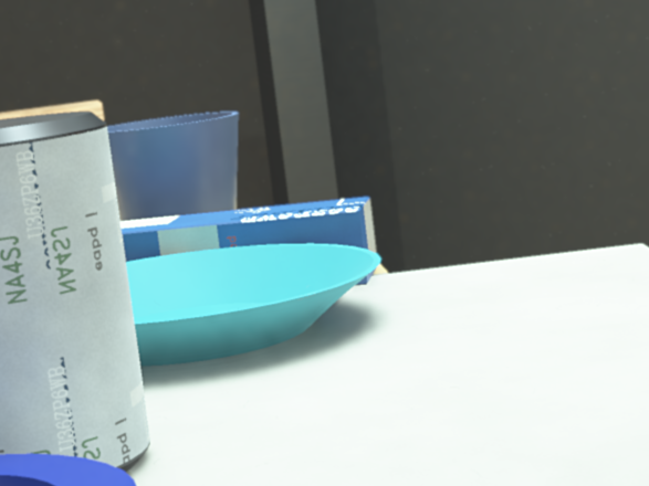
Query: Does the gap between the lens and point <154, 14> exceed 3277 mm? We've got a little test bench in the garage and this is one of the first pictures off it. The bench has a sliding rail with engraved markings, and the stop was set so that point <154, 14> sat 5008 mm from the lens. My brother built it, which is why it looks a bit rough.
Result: Yes
